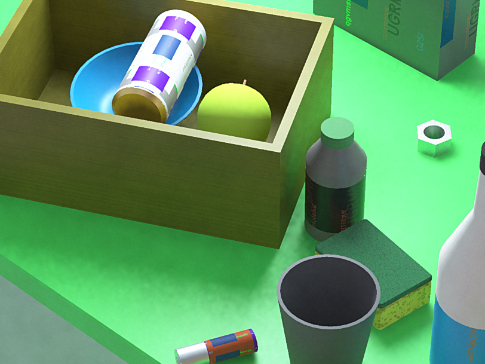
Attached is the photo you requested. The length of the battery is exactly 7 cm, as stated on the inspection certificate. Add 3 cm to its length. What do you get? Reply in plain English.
Going by the figure you gave, it's 10 cm.
